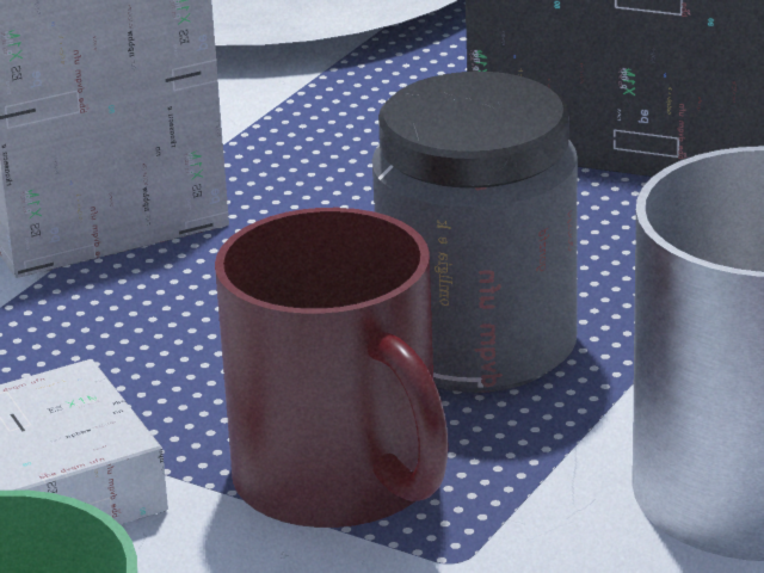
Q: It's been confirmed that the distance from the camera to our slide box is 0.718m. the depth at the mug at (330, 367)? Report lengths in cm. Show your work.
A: Actual size ≈ 7.3 cm
Edge pixels: (224, 376), (433, 358)
Apparent size = √((433 − 224)² + (376 − 358)²) = 210 px
Focal length ≈ 2550 px
Distance from the camera = focal length × actual size / apparent size = 2550 × 7.3 / 210 = 88.6 cm
